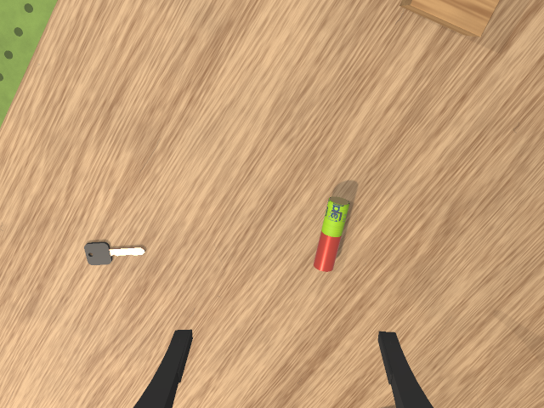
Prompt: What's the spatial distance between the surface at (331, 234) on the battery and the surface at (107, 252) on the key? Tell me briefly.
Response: Looks like 20.1 cm.

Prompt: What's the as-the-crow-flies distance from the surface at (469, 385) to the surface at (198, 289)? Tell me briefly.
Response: Just about 29.7 cm.

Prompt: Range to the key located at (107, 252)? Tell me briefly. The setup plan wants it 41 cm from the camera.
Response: 42.6 cm, roughly.

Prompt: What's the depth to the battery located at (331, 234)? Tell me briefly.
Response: The battery located at (331, 234) sits about 39.7 cm away.

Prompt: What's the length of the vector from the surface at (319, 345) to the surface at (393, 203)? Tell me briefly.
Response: The distance is about 16.3 cm.

